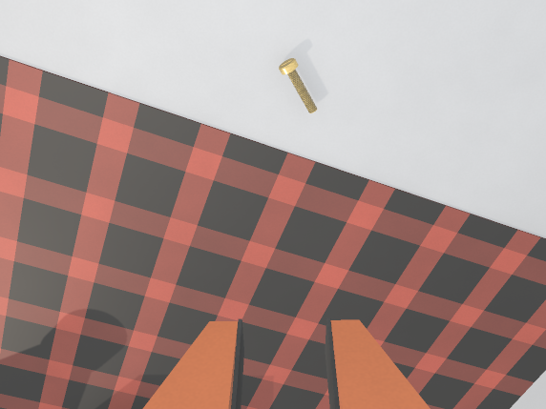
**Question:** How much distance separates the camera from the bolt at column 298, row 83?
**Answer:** 22.4 centimetres

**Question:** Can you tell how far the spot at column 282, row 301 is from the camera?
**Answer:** 29.3 centimetres

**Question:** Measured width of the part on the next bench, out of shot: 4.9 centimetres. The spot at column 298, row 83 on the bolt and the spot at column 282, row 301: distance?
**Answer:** 12.2 centimetres

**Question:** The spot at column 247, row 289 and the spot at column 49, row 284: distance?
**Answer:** 10.2 centimetres

